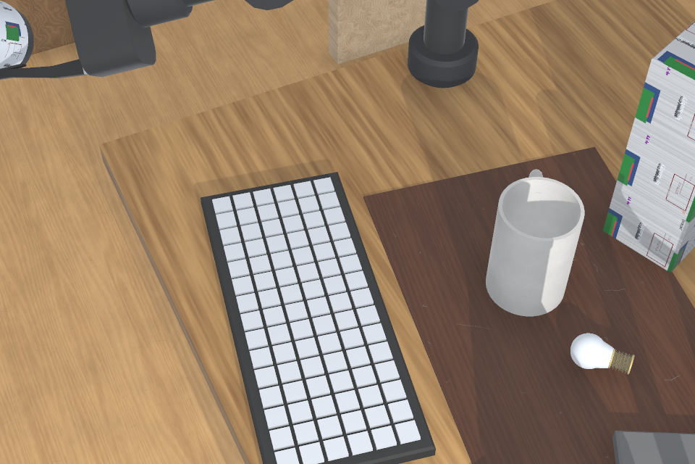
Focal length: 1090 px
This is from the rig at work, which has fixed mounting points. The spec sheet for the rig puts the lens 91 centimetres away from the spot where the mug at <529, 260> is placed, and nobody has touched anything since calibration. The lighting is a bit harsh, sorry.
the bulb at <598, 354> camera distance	91 centimetres.
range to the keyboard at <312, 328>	94 centimetres.
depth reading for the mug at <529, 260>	91 centimetres.
